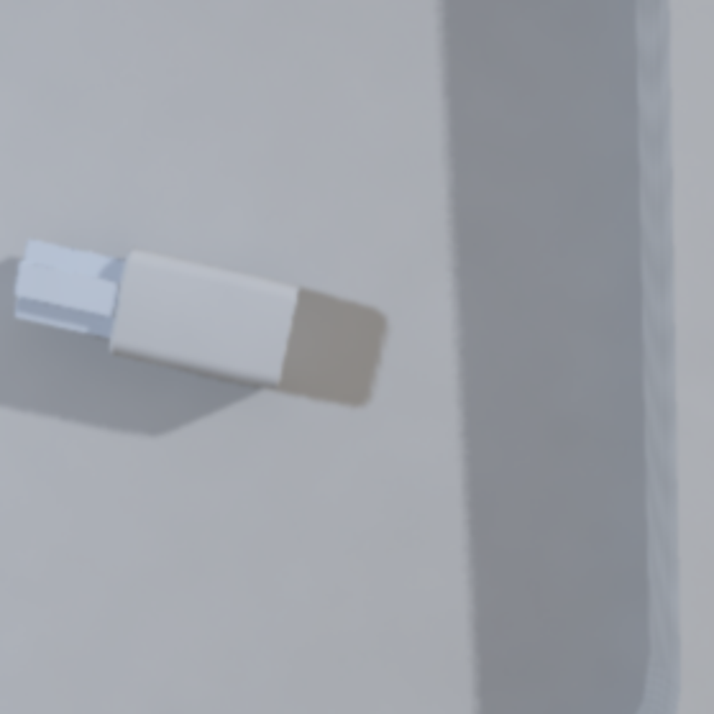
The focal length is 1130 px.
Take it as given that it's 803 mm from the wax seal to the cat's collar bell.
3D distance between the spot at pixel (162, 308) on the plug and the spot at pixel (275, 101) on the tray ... 37 mm.
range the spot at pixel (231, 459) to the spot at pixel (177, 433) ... 10 mm.
